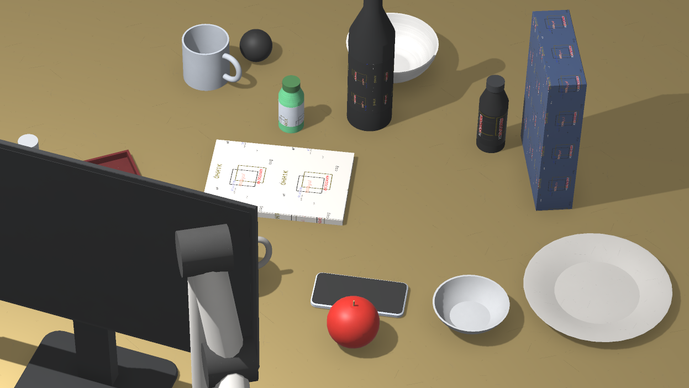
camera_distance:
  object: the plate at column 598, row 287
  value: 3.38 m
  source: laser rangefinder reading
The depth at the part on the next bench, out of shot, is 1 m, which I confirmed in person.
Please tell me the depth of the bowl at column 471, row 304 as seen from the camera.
3.35 m from the camera.

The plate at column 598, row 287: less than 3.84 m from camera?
Yes.

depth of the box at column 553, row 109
That's 3.35 m.

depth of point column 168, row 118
3.62 m from the camera.

